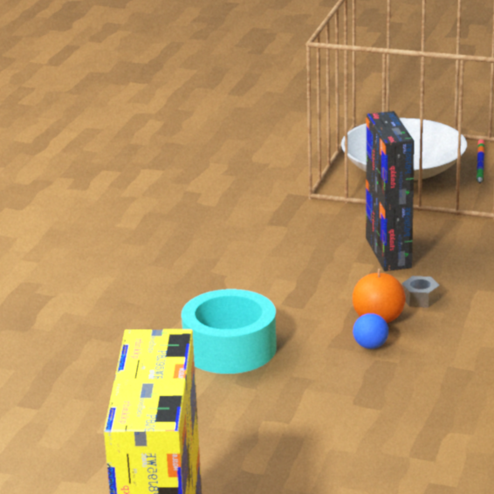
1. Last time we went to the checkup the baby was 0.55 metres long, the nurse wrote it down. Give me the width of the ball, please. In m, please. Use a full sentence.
The width of the ball is 0.04 metres.
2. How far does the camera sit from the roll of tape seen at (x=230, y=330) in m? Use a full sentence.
The distance from the camera to the roll of tape seen at (x=230, y=330) is 1.83 metres.
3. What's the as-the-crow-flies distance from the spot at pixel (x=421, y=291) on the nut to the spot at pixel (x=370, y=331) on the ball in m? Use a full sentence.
The straight-line distance between the spot at pixel (x=421, y=291) on the nut and the spot at pixel (x=370, y=331) on the ball is 0.12 metres.
